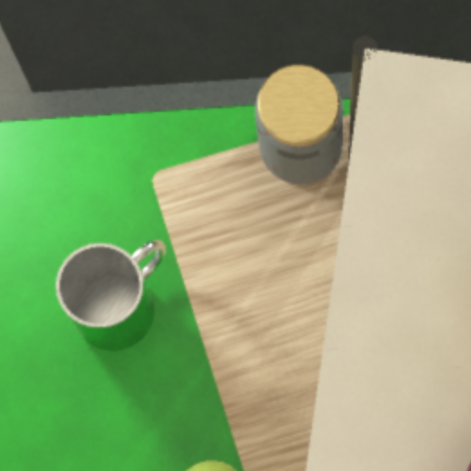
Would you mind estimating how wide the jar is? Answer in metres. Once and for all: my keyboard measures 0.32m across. 0.08m
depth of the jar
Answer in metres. 1.61m
